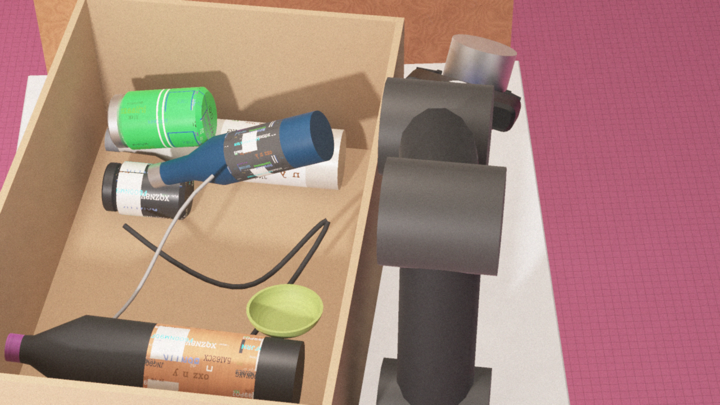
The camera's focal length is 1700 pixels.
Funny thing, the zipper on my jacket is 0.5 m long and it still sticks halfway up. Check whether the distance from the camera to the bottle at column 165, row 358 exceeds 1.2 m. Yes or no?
yes
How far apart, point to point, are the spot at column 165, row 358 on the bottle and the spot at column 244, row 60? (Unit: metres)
0.5 m
